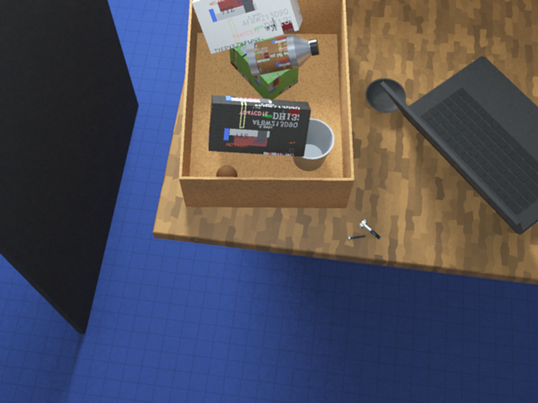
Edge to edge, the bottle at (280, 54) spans 0.06 m.
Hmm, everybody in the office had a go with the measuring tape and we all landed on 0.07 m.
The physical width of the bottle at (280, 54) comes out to 0.07 m.
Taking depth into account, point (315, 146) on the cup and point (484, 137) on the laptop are 0.39 m apart.
